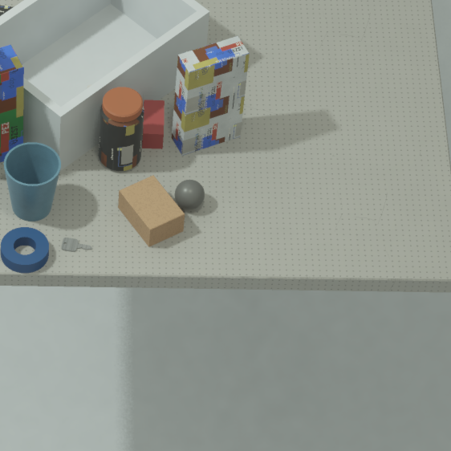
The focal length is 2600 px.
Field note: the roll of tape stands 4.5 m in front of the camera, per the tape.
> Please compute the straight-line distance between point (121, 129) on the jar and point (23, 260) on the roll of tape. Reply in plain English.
Straight line: 0.29 m.
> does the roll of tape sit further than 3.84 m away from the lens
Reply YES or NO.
YES
